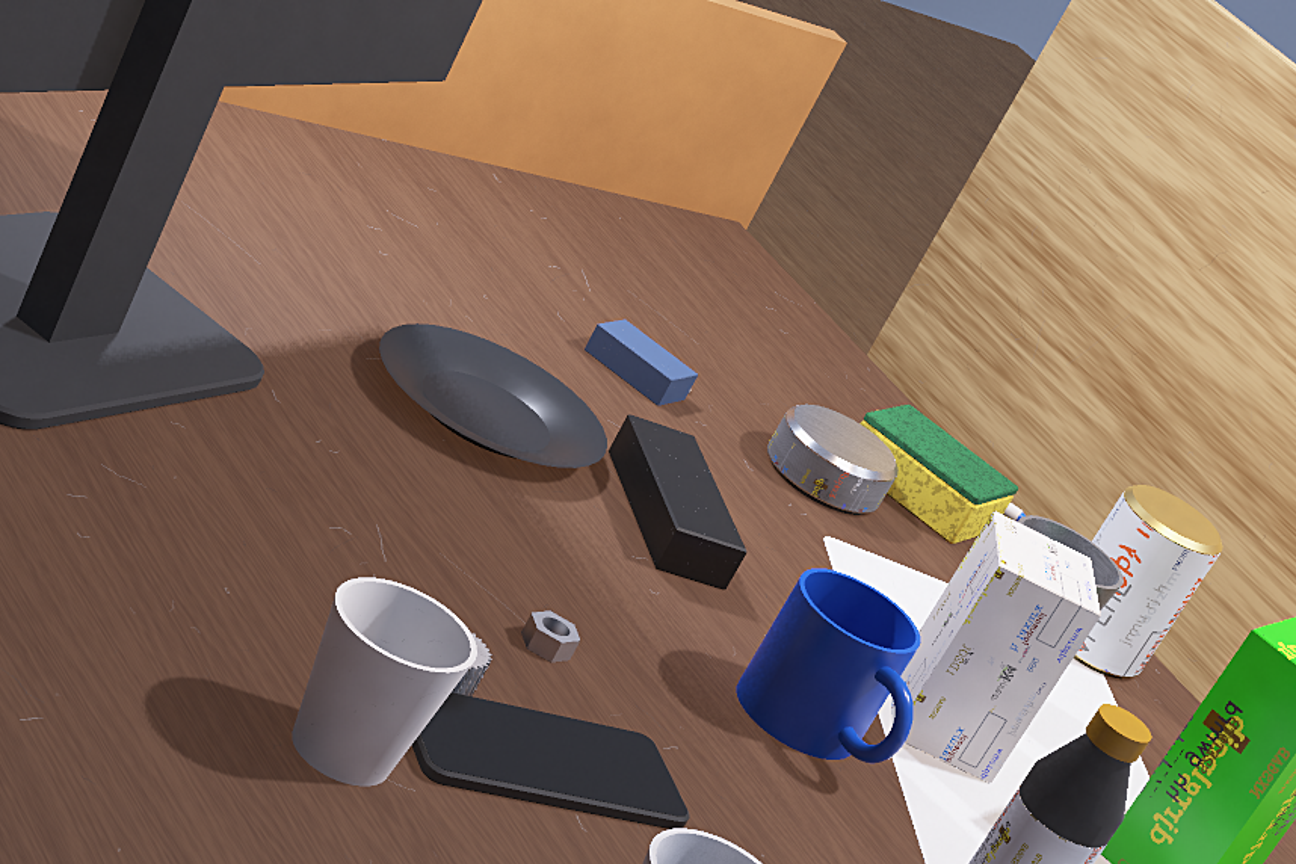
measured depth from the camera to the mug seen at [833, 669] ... 143 centimeters
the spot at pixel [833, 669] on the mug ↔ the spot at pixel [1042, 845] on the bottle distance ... 17 centimeters
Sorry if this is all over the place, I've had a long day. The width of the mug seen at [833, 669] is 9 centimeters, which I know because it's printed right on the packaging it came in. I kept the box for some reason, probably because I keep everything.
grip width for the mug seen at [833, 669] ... 9 centimeters
